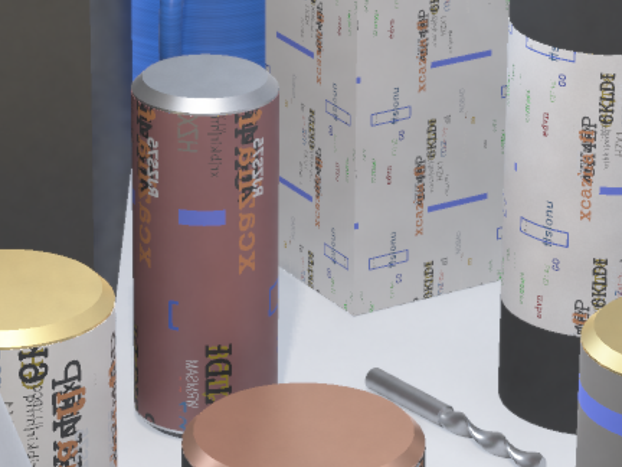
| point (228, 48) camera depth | 165 cm |
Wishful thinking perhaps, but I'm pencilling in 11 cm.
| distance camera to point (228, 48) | 165 cm |
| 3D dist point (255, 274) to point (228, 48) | 30 cm |
